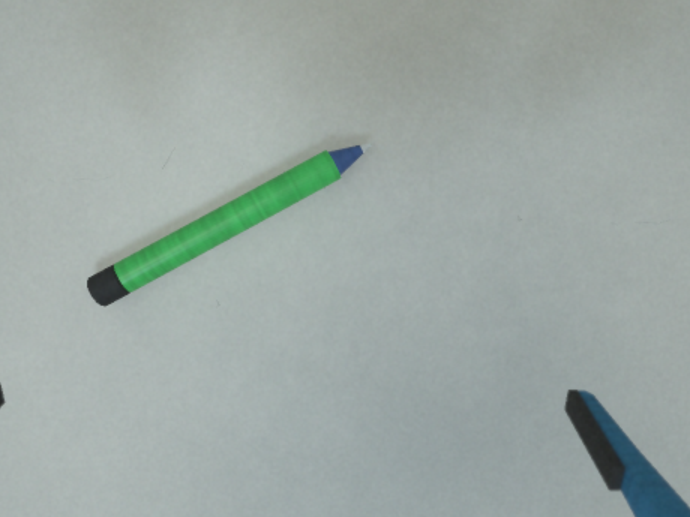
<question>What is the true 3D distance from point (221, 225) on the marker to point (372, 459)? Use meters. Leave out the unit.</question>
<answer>0.097</answer>
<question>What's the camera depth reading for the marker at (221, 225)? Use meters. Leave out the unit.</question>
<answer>0.199</answer>
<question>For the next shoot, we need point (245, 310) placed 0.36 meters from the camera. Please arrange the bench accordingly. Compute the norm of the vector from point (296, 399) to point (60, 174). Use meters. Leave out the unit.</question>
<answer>0.116</answer>
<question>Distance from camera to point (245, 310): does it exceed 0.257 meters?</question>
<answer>no</answer>
